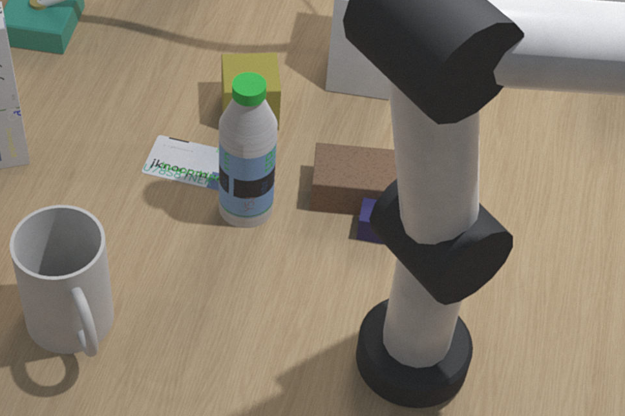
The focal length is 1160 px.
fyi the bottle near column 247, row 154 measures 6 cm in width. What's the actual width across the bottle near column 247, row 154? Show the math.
True size = 6.0 cm (as stated)
So the width is 6.0 cm.
